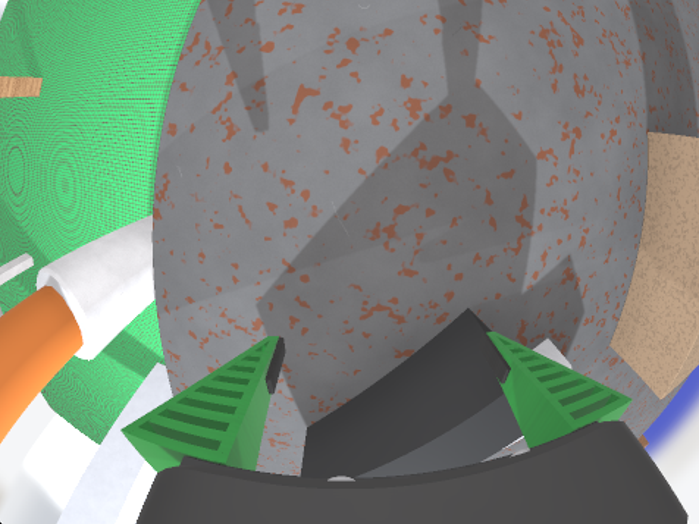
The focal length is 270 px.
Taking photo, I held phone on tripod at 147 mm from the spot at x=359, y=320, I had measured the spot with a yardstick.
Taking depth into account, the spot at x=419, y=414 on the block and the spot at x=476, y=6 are 206 mm apart.
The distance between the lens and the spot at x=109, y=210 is 1036 mm.
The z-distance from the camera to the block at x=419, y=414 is 118 mm.
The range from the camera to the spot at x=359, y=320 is 147 mm.
